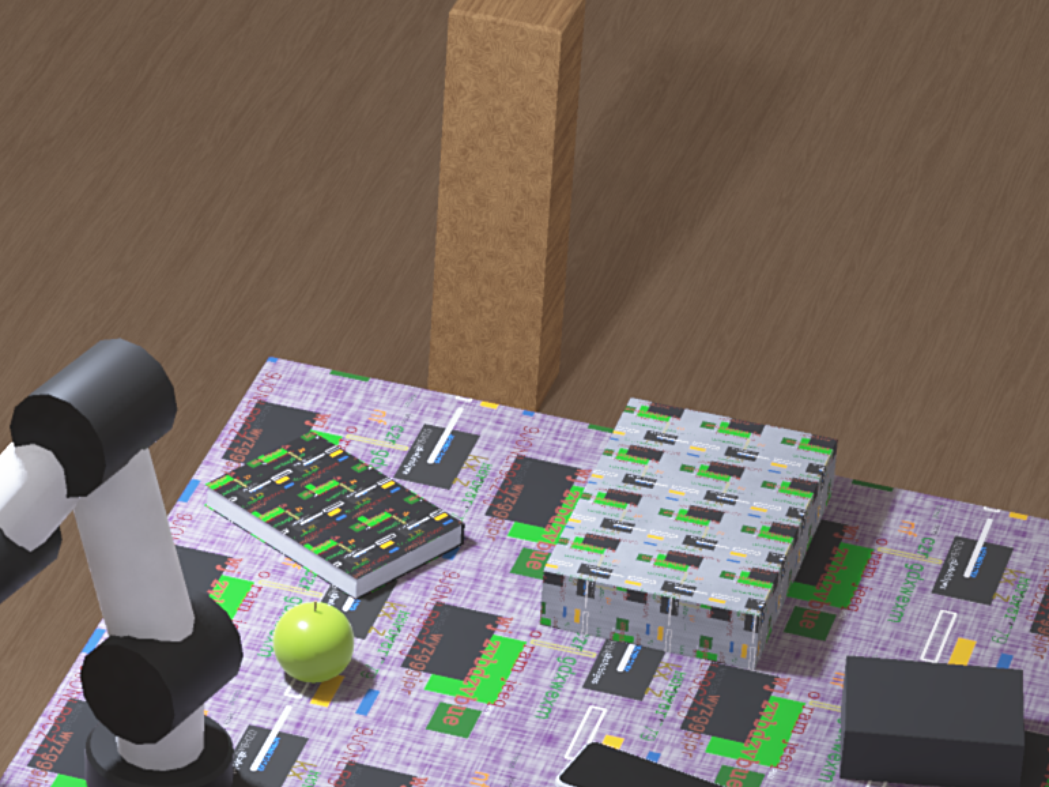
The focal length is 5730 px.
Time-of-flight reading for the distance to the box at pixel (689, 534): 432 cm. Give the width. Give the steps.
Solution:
Distance from the camera ≈ 432.0 cm (from the question)
Endpoints: (574, 508), (803, 556)
Size in pixels = √((803 - 574)² + (556 - 508)²) = 234 px
True size = distance from the camera × size in pixels / focal length = 432.0 × 234 / 5730 = 17.6 cm
